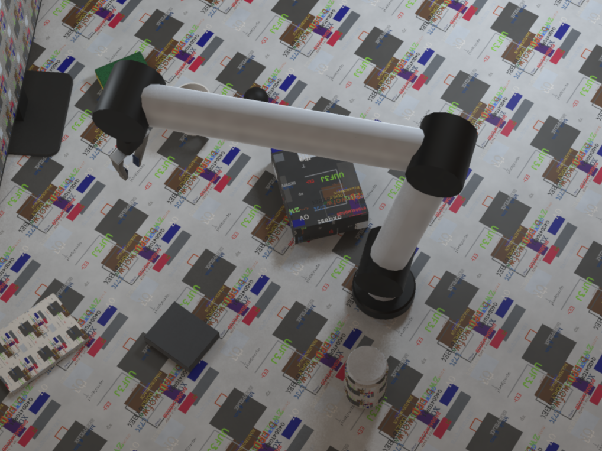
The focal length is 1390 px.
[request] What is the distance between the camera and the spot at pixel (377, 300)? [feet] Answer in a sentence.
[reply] In camera coordinates, the spot at pixel (377, 300) has a depth of 9.3 ft.
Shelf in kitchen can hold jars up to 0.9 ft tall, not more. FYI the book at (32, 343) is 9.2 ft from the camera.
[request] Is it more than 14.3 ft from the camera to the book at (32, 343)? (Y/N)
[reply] N
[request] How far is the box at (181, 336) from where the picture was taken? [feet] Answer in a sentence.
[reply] Along the camera's viewing axis, the box at (181, 336) is 9.2 ft out.
